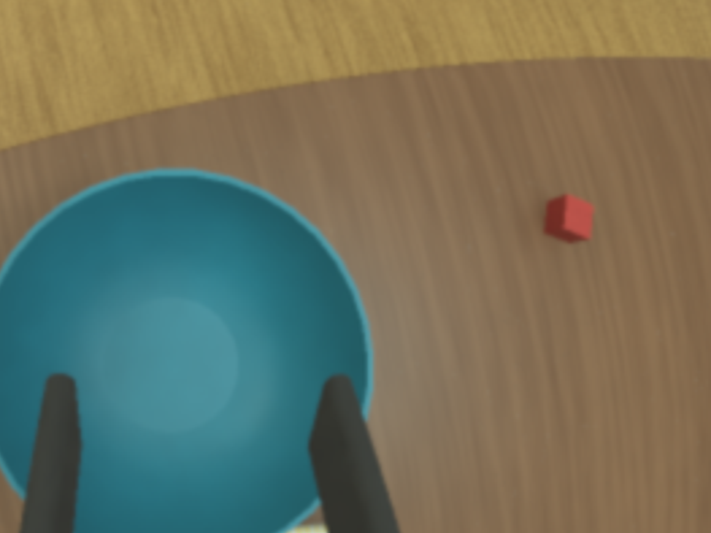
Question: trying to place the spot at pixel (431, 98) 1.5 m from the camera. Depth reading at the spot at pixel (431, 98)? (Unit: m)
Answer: Approx. 0.412 meters.

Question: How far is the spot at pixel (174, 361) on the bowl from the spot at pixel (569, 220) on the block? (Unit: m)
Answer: Approx. 0.272 meters.

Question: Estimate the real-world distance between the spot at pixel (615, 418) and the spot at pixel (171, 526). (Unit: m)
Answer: Approx. 0.329 meters.

